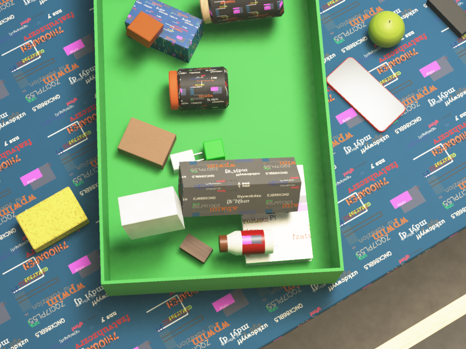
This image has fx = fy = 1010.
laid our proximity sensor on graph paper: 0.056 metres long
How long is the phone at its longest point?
roughly 0.15 metres
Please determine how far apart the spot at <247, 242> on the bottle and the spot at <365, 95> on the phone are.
roughly 0.38 metres
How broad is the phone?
roughly 0.07 metres
